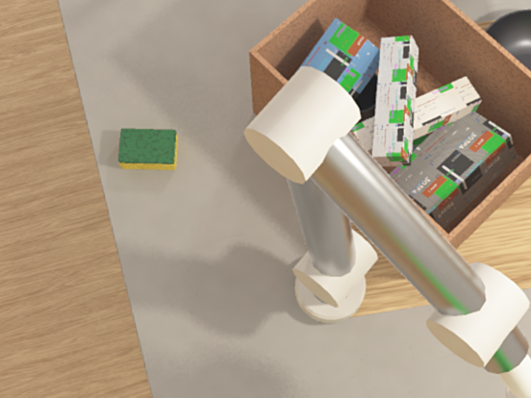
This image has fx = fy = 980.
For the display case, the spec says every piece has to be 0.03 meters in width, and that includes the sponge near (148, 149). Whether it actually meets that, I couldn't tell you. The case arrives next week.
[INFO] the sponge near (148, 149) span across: 0.06 meters
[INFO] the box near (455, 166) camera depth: 1.43 meters
